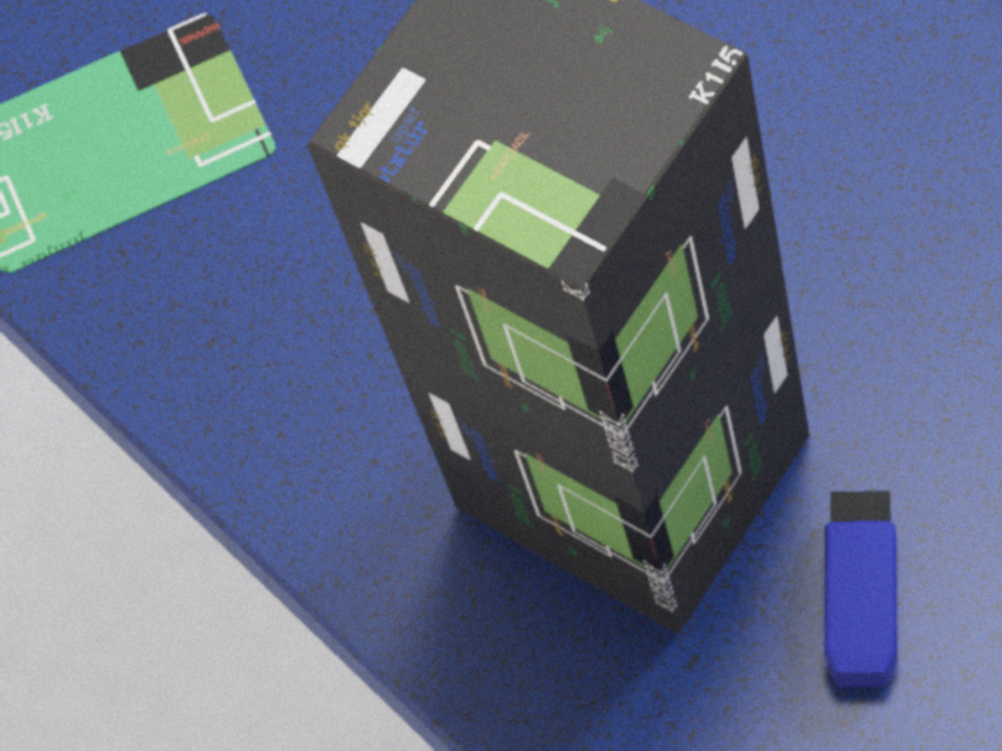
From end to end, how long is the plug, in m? Approximately 0.05 metres.
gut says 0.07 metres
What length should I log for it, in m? It's about 0.05 metres long.
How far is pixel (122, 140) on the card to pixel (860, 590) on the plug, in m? Approximately 0.26 metres.
